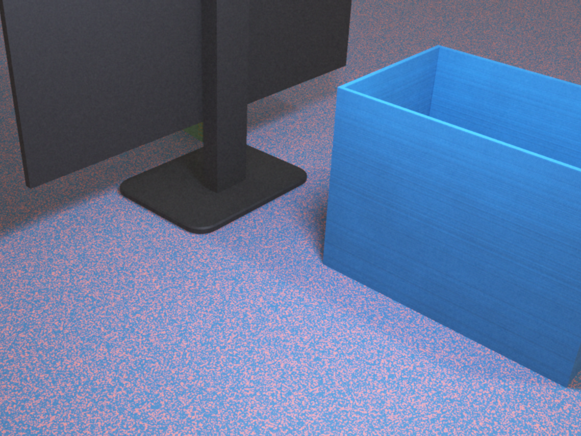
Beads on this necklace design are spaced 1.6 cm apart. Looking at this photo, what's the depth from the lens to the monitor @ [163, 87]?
89.8 cm
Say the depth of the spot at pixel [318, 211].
99.8 cm
